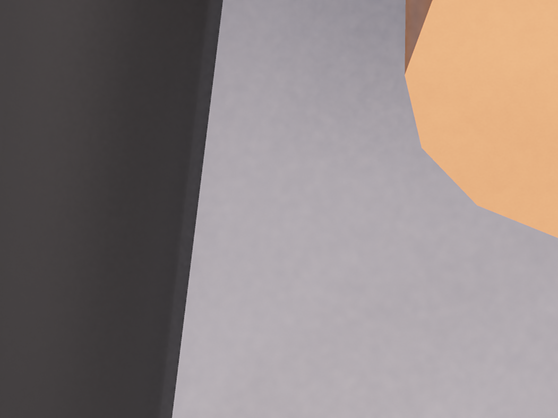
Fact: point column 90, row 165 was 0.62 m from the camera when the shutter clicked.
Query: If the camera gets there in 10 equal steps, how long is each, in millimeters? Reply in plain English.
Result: Going by the figure you gave, it's 62 millimetres.
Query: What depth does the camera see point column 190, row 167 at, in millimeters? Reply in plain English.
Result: Point column 190, row 167 has a depth from the camera of 648 millimetres.
